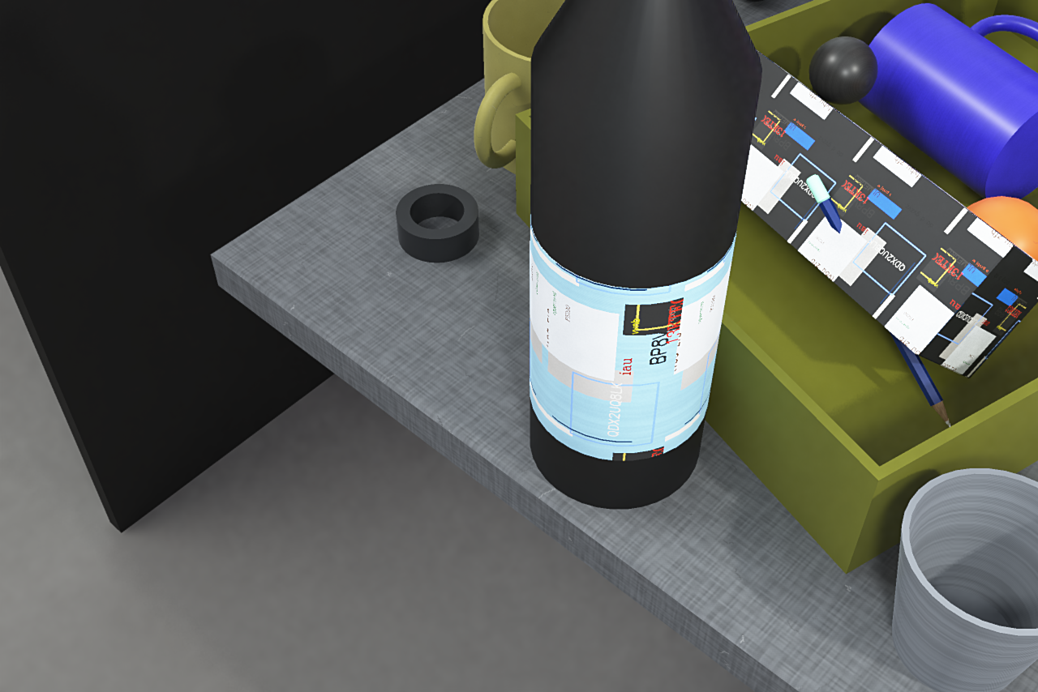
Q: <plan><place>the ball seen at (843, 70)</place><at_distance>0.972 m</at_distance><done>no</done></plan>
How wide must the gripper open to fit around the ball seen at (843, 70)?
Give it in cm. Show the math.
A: Depth ≈ 74.3 cm
Edge pixels: (809, 70), (877, 70)
Size in pixels = 877 - 809 = 68 px
Focal length ≈ 1270 px
True size = depth · size in pixels / focal length = 74.3 · 68 / 1270 = 4.0 cm
